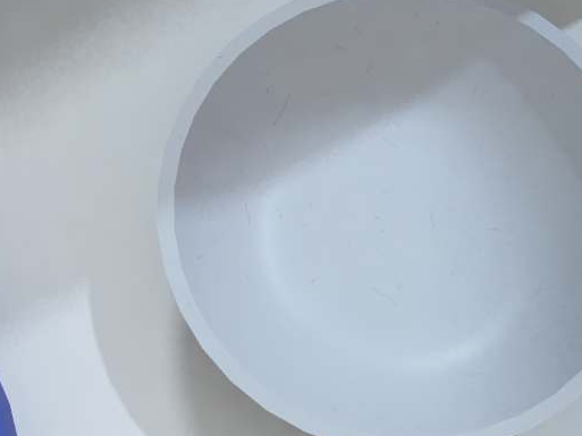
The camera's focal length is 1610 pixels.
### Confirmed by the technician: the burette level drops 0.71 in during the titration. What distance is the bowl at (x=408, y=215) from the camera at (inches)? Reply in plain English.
12.2 in, roughly.

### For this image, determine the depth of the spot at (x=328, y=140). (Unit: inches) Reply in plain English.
Looks like 12.4 in.

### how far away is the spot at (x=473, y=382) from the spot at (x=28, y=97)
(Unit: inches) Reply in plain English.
Approximately 4.1 in.

